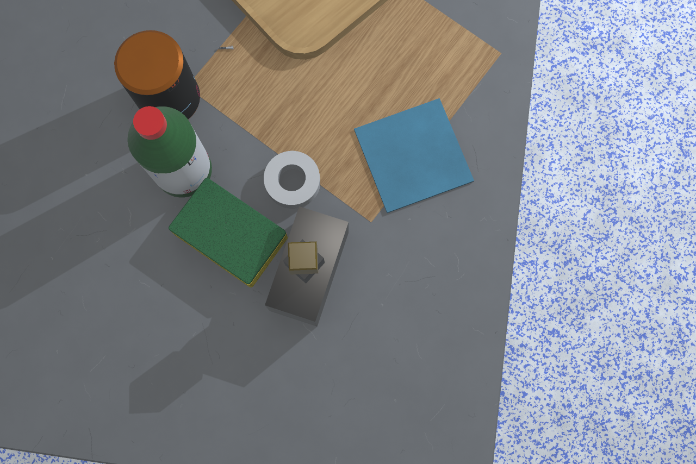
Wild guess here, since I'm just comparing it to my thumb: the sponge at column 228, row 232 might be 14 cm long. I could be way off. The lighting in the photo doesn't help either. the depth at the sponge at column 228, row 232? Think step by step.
Actual size ~ 11.7 cm
Endpoints: (186, 202), (271, 261)
Size in the image = sqrt((271 - 186)**2 + (261 - 202)**2) = 103 px
Focal length ~ 830 px
Distance = focal length * actual size / size in the image = 830 * 11.7 / 103 = 94.3 cm
